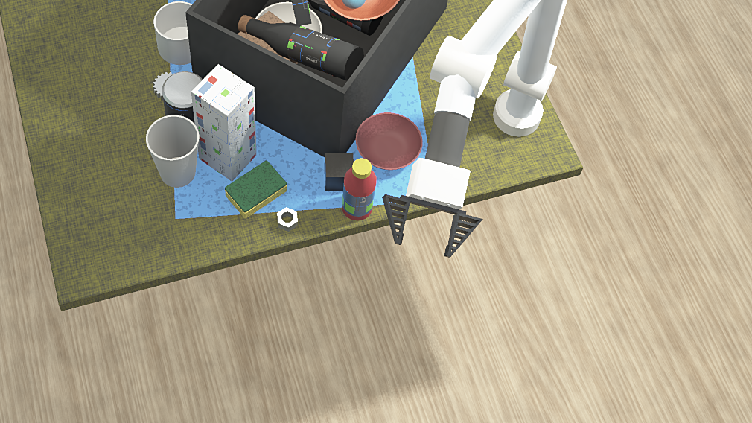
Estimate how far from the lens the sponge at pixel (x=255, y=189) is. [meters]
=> about 1.89 m
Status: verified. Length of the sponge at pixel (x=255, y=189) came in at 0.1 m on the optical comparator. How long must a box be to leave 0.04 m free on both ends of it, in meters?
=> 0.18 m
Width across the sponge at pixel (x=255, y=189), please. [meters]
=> about 0.07 m
